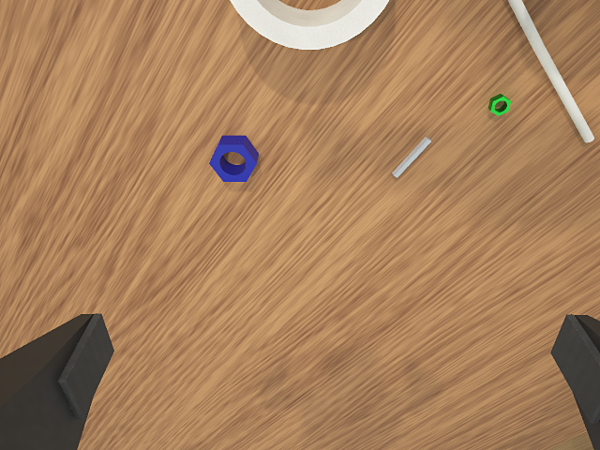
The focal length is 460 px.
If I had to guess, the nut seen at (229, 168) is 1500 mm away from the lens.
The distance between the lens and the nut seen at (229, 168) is 366 mm.
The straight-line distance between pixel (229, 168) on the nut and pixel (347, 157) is 95 mm.
